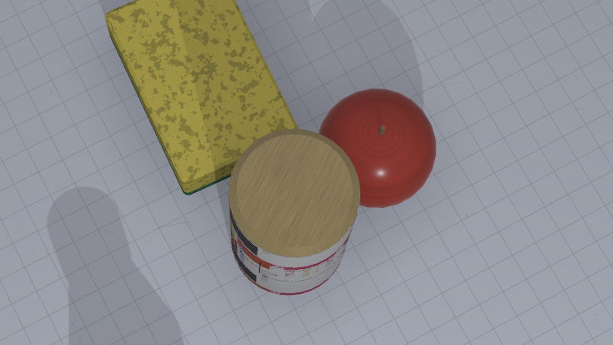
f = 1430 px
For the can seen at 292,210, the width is 63 millimeters.
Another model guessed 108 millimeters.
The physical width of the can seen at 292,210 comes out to 63 millimeters.
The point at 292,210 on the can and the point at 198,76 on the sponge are 142 millimeters apart.
